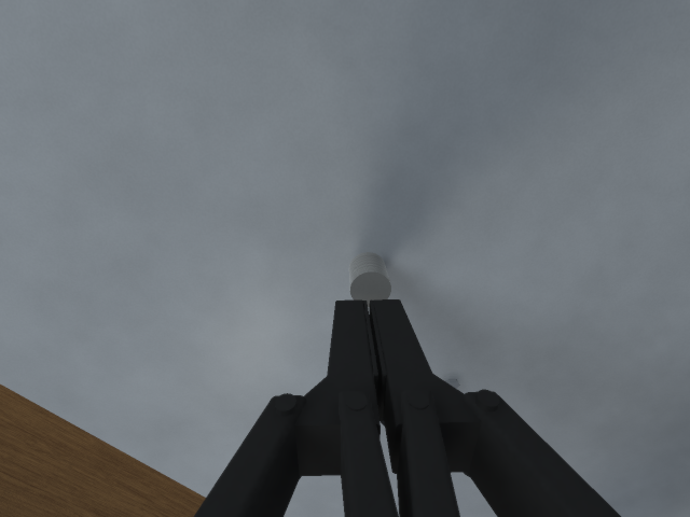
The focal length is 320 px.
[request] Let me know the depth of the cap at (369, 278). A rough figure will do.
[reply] 12 cm
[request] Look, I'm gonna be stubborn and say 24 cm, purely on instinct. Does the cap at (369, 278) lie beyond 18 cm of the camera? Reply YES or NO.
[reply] NO
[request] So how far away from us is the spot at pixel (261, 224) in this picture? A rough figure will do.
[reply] 13 cm
